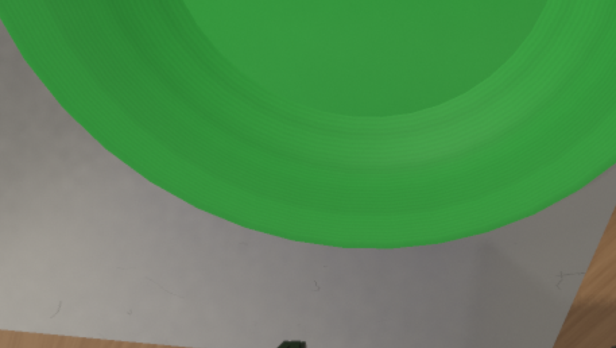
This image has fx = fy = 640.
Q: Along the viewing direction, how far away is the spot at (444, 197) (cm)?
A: The range from the camera to the spot at (444, 197) is 22.1 centimetres.
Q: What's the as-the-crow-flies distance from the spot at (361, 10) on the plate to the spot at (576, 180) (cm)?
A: A string stretched from the spot at (361, 10) on the plate to the spot at (576, 180) would measure 8.9 centimetres.
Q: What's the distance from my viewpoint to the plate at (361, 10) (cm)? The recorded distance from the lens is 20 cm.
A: The plate at (361, 10) has a depth from the camera of 20 centimetres.
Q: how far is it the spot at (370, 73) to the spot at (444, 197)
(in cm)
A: Going straight from the spot at (370, 73) to the spot at (444, 197) covers 5.2 centimetres.
